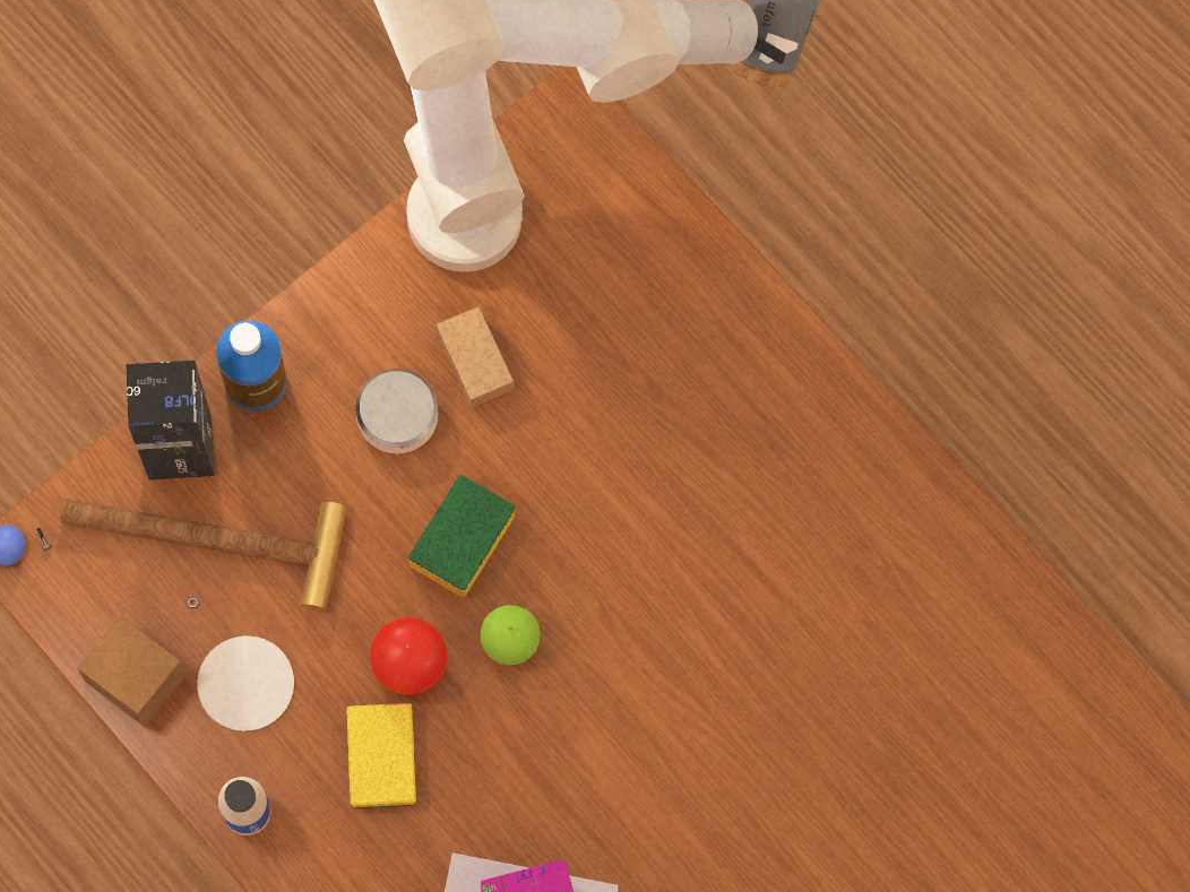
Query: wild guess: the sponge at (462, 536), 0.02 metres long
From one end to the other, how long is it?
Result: ~0.11 metres
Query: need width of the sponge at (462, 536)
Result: ~0.07 metres
